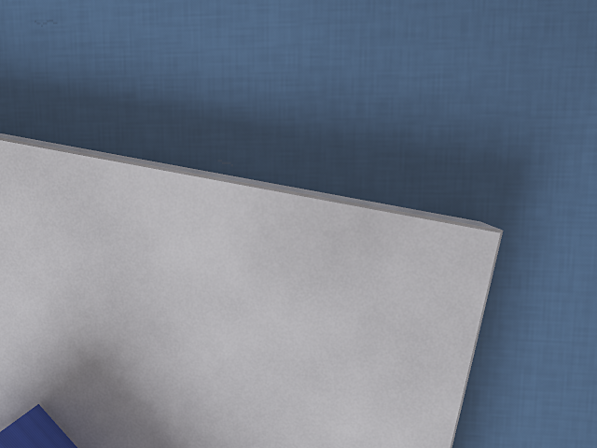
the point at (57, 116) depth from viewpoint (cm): 16
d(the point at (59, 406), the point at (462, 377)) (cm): 12
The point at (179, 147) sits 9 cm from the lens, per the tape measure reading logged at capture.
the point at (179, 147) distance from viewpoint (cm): 9
